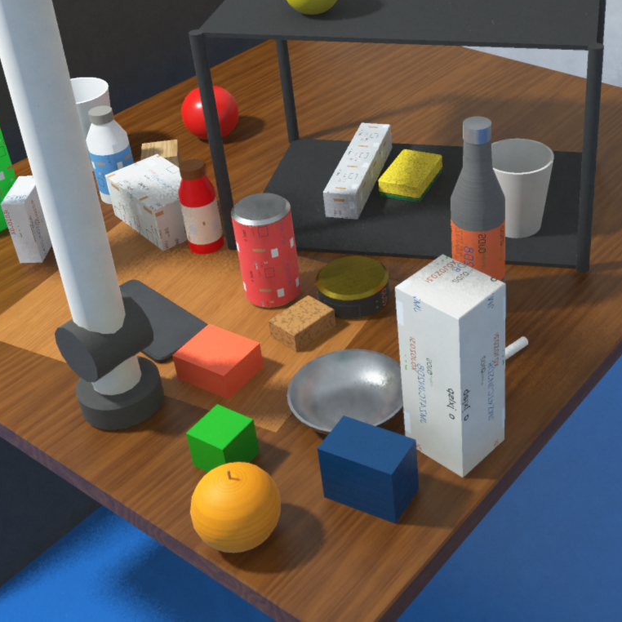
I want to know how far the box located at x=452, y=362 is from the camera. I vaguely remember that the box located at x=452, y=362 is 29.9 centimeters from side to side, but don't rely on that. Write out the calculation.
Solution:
Real size: about 9.5 cm
Endpoints: (401, 365), (505, 366)
Apparent size = sqrt((505 - 401)^2 + (366 - 365)^2) = 104 px
Focal length: about 1010 px
Distance = focal length * real size / apparent size = 1010 * 9.5 / 104 = 92.3 cm
